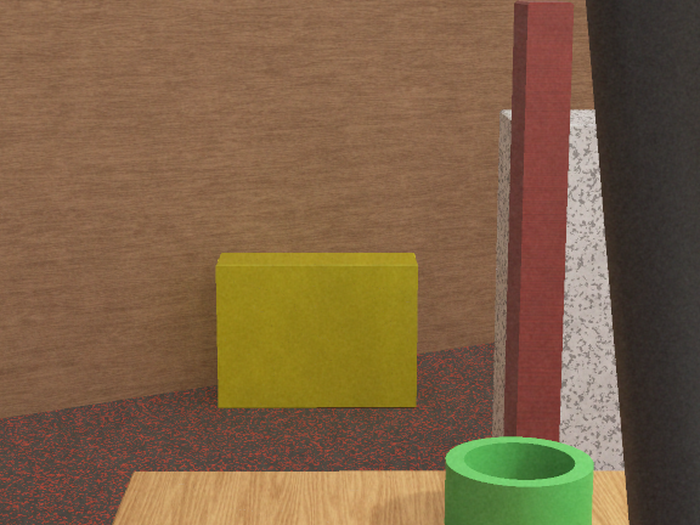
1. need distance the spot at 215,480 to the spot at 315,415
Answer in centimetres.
Approx. 308.8 cm.
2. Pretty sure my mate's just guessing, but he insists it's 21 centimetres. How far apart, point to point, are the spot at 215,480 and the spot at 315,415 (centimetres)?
Approx. 308.8 cm.
